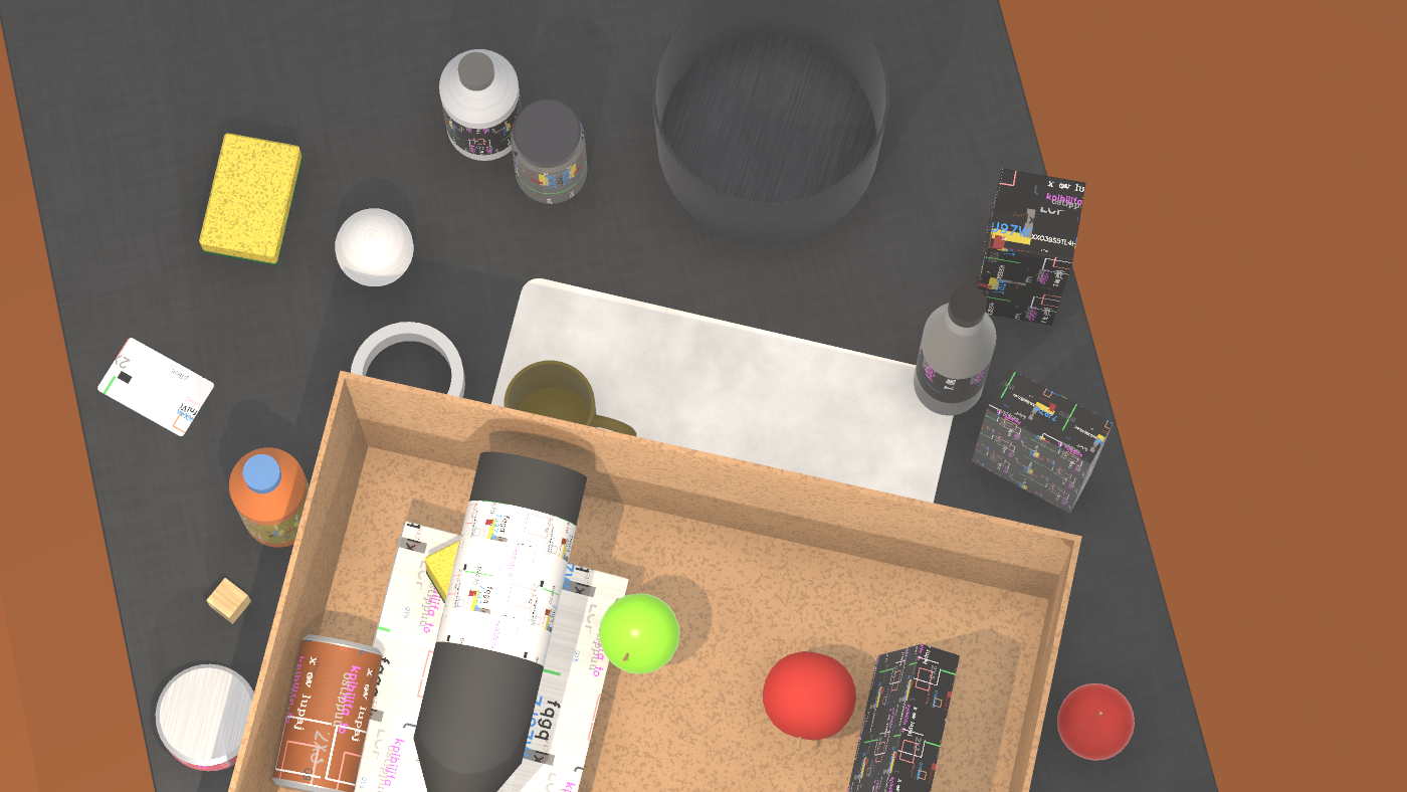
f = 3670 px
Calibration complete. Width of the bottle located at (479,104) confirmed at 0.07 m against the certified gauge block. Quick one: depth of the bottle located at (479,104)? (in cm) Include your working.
True span = 7.0 cm (from the question)
Edges: (444, 111), (520, 98)
Span in pixels = sqrt((520 - 444)^2 + (111 - 98)^2) = 77 px
Depth = focal length * true span / span in pixels = 3670 * 7.0 / 77 = 333.6 cm
